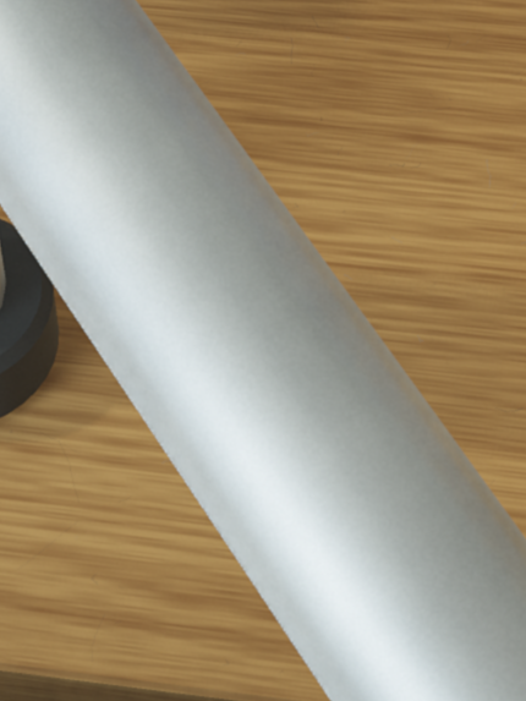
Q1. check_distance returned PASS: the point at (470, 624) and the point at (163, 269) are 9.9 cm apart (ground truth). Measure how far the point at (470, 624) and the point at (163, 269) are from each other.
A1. 9.9 cm

